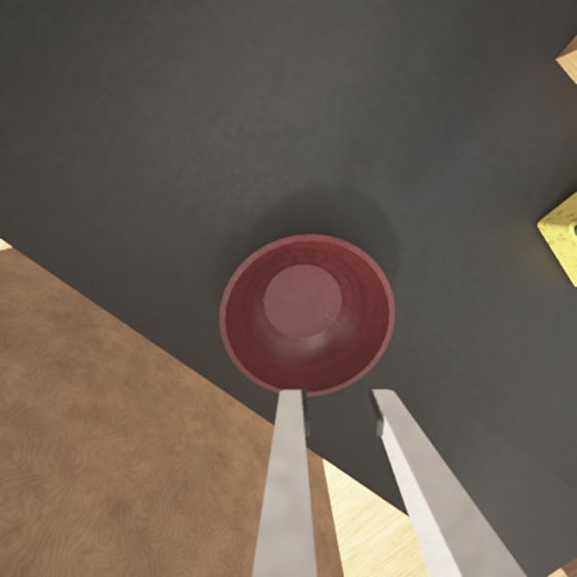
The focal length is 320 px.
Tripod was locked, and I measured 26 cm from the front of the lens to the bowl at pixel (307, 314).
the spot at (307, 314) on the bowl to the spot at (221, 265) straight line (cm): 8.1
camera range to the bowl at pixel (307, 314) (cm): 26
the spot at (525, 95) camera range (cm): 22.2
